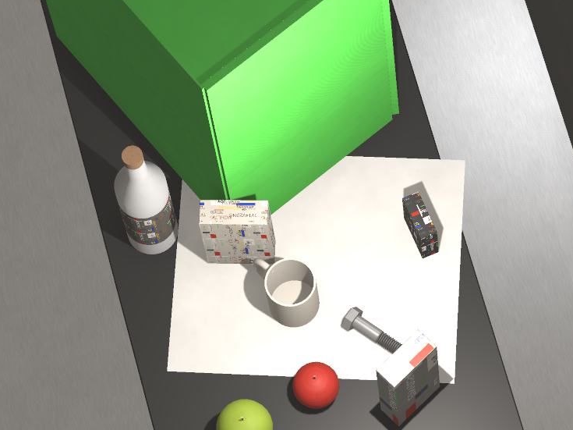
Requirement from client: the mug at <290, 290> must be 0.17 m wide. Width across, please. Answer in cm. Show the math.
Distance from the camera ≈ 533.8 cm
Endpoints: (267, 296), (315, 278)
Span in the image = √((315 − 267)² + (296 − 278)²) = 51 px
Focal length ≈ 3630 px
Physical span = distance from the camera × span in the image / focal length = 533.8 × 51 / 3630 = 7.5 cm
